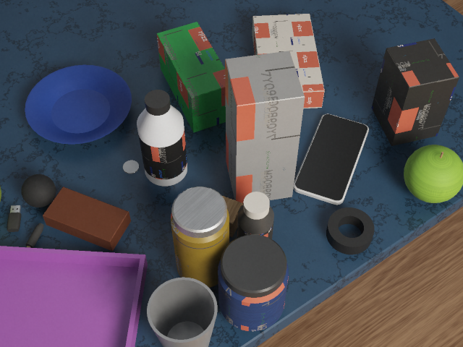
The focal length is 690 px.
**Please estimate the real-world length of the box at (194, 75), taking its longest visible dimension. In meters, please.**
0.151 meters, roughly.

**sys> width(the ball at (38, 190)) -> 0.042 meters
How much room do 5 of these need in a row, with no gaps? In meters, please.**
That would be 0.21 meters.

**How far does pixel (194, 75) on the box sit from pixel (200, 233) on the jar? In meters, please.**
Straight line: 0.29 meters.

